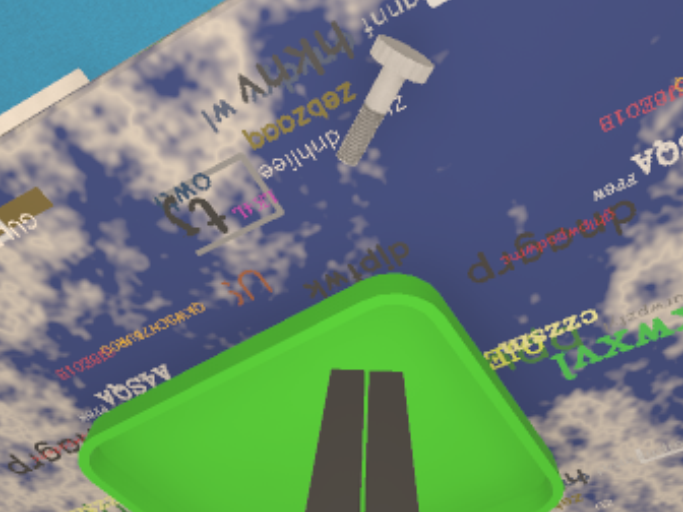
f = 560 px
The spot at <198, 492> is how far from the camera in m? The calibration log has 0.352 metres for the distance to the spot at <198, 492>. 0.352 metres.
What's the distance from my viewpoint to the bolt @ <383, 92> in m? 0.198 metres.
